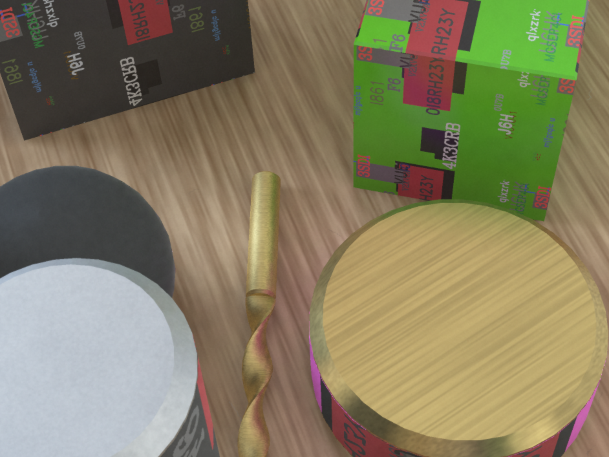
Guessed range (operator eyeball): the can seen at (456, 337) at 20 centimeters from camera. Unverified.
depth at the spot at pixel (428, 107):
38 centimeters.
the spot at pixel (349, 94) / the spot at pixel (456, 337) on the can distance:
13 centimeters.
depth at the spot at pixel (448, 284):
36 centimeters.
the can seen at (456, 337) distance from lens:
35 centimeters.
